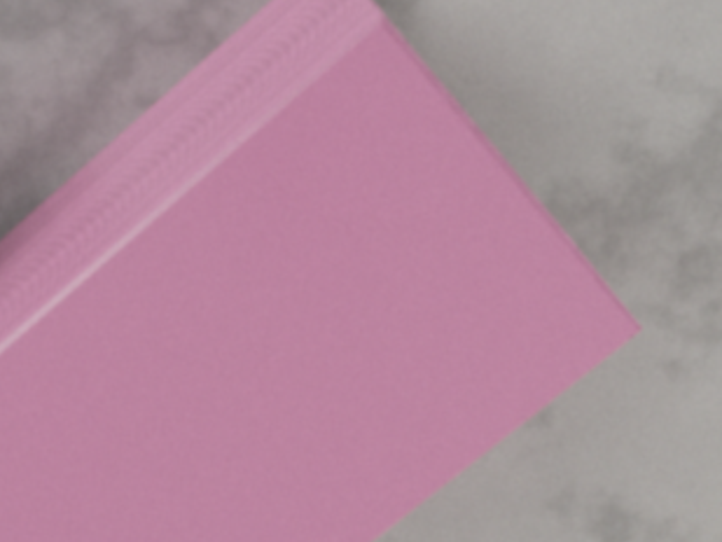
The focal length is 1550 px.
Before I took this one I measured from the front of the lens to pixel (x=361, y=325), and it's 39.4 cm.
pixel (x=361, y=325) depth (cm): 39.4
